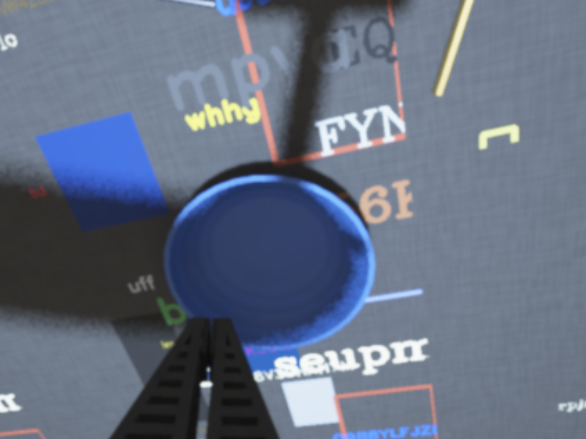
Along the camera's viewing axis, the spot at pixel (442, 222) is 29.5 centimeters out.
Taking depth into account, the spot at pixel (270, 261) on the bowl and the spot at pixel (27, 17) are 18.4 centimeters apart.
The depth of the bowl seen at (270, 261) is 30.3 centimeters.
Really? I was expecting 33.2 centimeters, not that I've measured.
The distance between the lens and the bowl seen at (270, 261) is 30.3 centimeters.
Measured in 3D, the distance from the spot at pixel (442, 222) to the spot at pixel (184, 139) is 15.3 centimeters.
